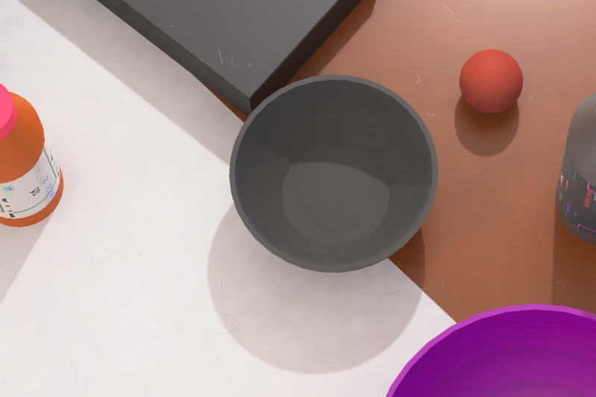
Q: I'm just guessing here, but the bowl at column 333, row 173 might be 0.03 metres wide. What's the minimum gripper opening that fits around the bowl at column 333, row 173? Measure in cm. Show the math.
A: Distance from the camera ~ 118.2 cm
Opposite edges: (262, 244), (405, 101)
Span in the image = sqrt((405 - 262)**2 + (244 - 101)**2) = 202 px
Focal length ~ 2220 px
Physical span = distance from the camera * span in the image / focal length = 118.2 * 202 / 2220 = 10.8 cm
